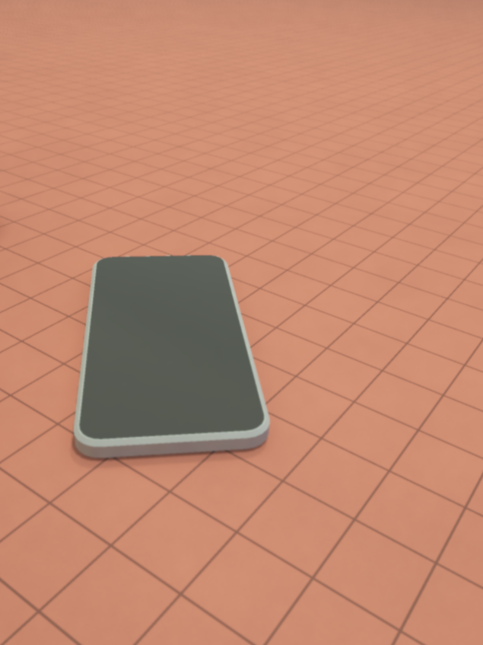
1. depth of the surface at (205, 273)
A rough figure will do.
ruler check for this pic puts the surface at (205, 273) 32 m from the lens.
Roughly 32 cm. The 32 m figure must have the wrong number or unit.
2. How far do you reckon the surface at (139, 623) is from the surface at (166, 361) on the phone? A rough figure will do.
about 11 cm
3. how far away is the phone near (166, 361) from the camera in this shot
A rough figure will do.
about 25 cm
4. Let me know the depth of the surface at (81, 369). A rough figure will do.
about 25 cm
